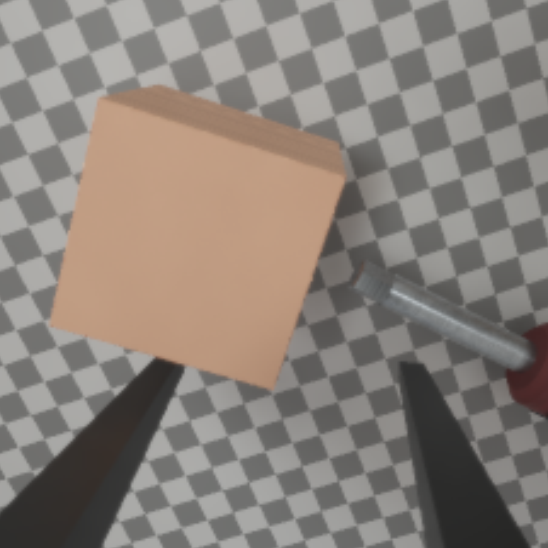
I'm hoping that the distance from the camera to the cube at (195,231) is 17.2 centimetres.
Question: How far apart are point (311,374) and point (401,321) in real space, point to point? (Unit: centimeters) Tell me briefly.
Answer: About 3.3cm.

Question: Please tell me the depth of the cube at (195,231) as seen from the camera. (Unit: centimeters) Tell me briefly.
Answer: About 13.5cm from the camera.

